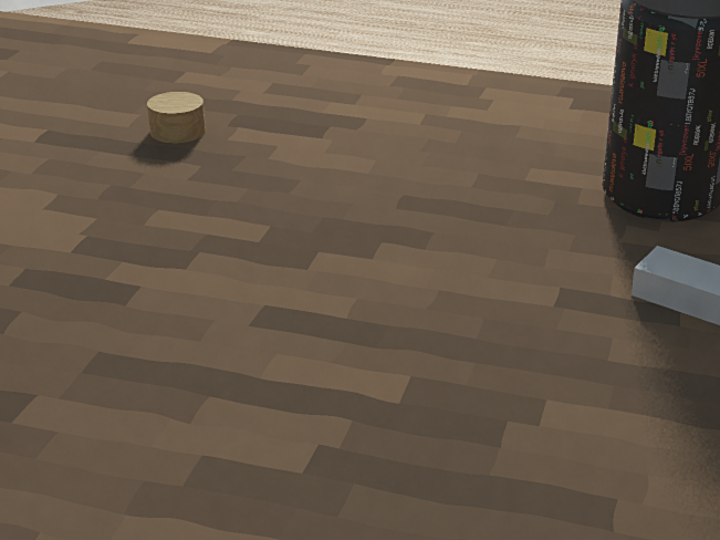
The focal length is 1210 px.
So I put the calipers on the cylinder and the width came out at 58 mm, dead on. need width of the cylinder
58 mm

